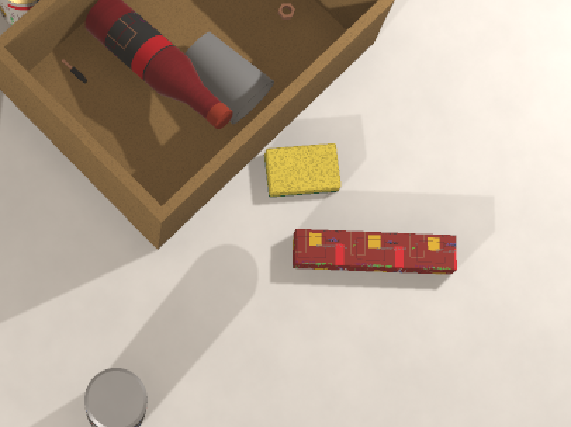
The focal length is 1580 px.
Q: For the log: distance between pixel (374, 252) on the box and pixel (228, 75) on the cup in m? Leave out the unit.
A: 0.29
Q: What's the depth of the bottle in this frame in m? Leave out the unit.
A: 1.99
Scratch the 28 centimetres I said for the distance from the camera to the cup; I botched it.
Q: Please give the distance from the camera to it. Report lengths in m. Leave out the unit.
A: 2.01
